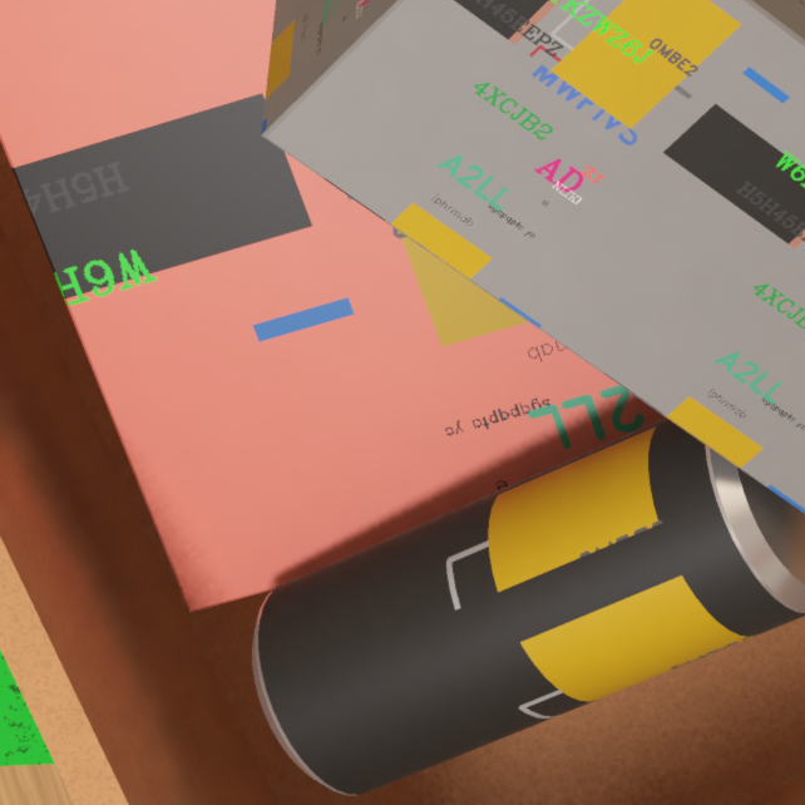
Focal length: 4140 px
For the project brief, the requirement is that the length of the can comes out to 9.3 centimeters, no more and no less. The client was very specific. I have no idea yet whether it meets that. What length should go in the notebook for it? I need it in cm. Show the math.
Depth ~ 94.0 cm
Endpoints: (262, 708), (782, 498)
Span in pixels = sqrt((782 - 262)**2 + (708 - 498)**2) = 561 px
True span = depth * span in pixels / focal length = 94.0 * 561 / 4140 = 12.7 cm
